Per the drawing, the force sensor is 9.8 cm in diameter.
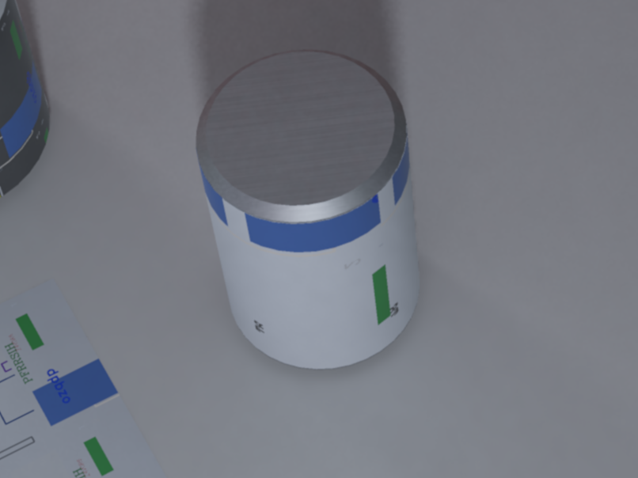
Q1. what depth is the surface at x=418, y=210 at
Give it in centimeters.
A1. 89.9 cm.

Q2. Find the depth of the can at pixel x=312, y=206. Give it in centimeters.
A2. 77.2 cm.

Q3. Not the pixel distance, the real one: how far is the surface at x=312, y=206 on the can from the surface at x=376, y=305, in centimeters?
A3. 7.4 cm.

